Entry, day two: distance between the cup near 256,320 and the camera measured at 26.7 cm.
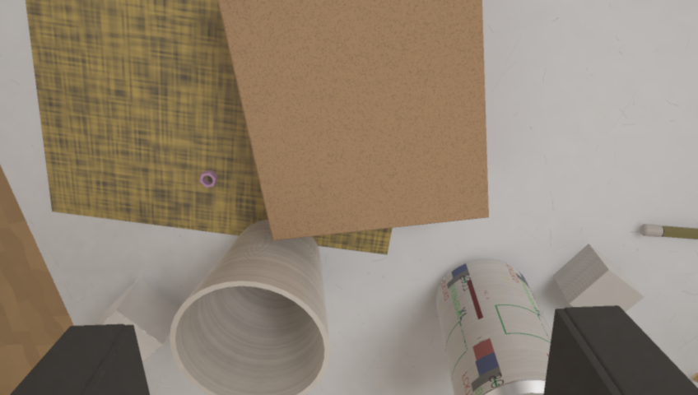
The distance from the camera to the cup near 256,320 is 26.7 cm.
